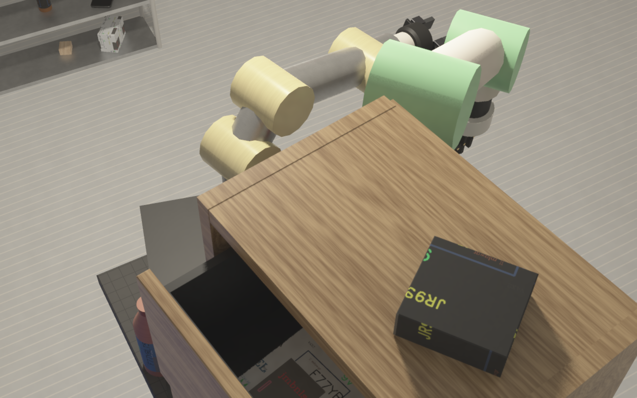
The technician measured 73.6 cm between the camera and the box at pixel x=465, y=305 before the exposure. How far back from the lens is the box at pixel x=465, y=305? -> 73.6 cm.
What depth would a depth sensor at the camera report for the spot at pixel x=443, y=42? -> Roughly 208.4 cm.
